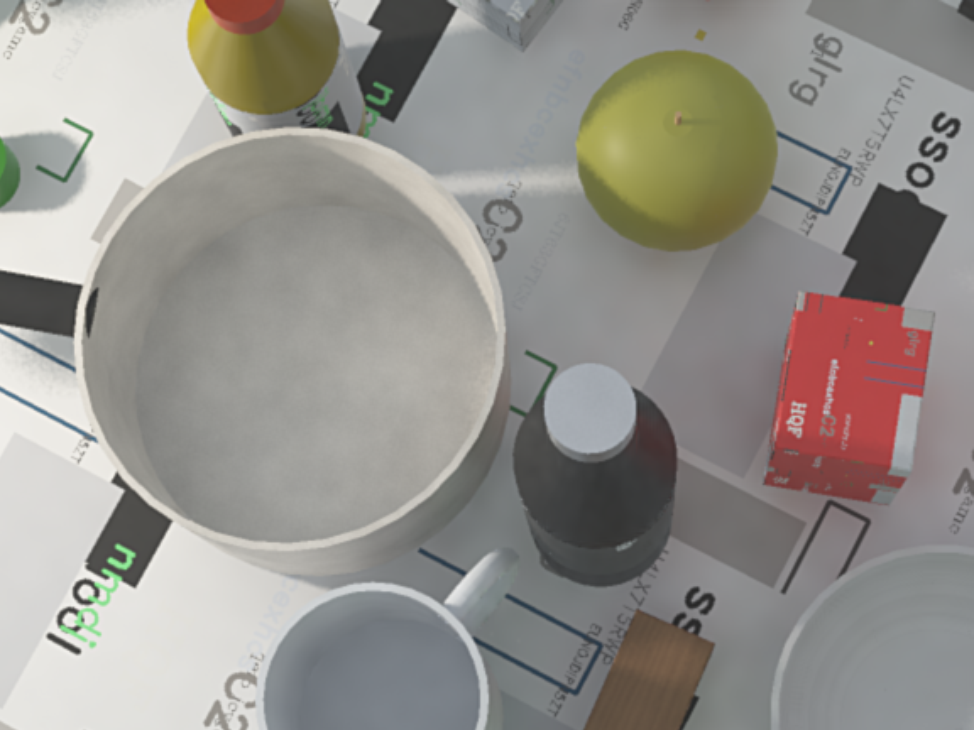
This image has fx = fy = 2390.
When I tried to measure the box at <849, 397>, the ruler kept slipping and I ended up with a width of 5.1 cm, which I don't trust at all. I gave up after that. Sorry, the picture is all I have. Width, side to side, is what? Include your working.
Depth ≈ 92.0 cm
Edges: (778, 387), (920, 409)
Size in the image = √((920 − 778)² + (409 − 387)²) = 144 px
Actual size = depth × size in the image / focal length = 92.0 × 144 / 2390 = 5.5 cm
